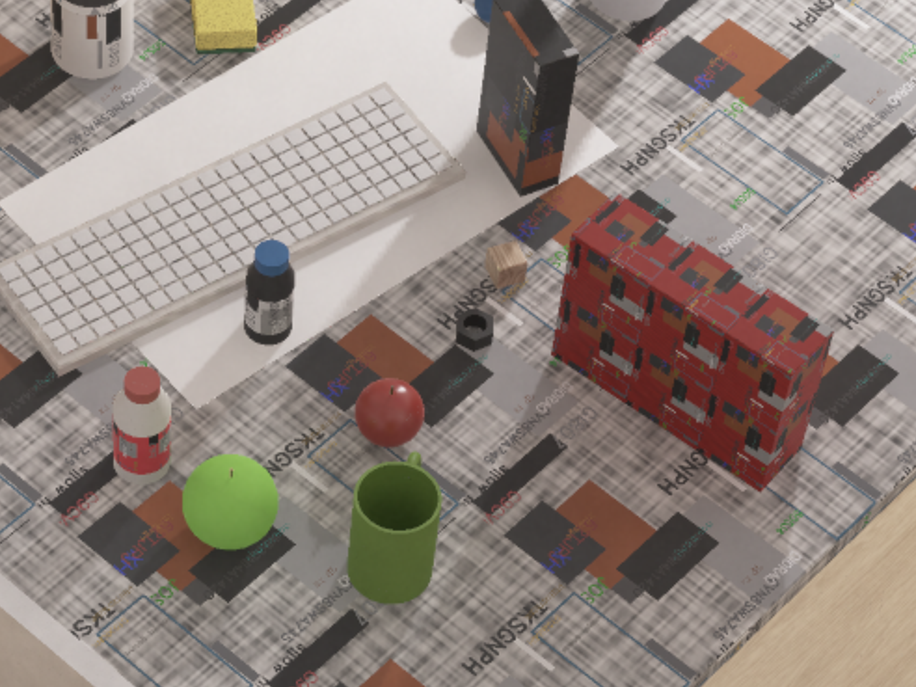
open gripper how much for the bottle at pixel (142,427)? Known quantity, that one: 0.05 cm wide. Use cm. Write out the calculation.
0.05 cm can't be right, so I'll go by the picture.
Depth ≈ 276.6 cm
Edges: (114, 425), (170, 425)
Apparent span = 170 − 114 = 56 px
Focal length ≈ 3310 px
Physical span = depth × apparent span / focal length = 276.6 × 56 / 3310 = 4.7 cm
